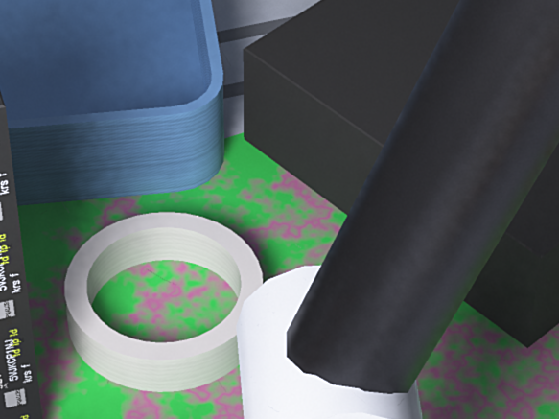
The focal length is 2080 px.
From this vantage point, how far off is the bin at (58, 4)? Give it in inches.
47.1 in
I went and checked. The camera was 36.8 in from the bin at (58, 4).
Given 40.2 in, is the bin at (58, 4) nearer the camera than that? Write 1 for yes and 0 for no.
1
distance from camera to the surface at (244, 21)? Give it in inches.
36.7 in
